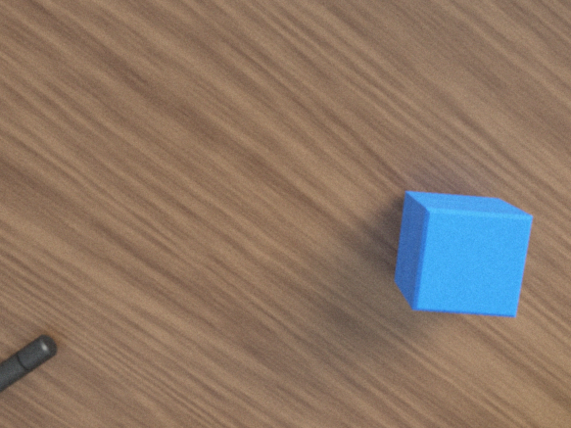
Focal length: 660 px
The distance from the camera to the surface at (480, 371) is 10.7 inches.
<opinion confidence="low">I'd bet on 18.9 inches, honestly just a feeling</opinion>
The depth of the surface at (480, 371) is 10.7 inches.
